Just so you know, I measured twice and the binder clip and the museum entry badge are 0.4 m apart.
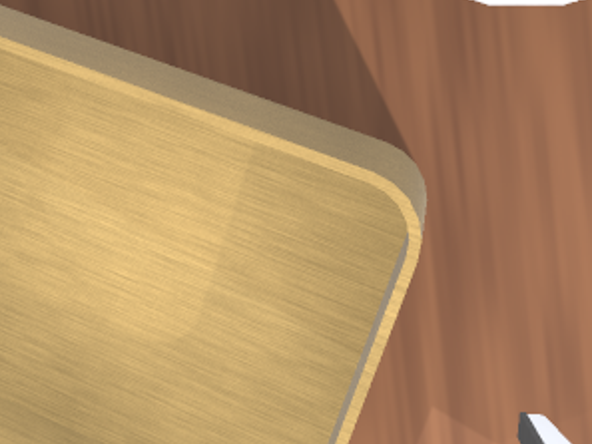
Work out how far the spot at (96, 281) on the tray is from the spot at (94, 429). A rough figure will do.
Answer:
0.04 m
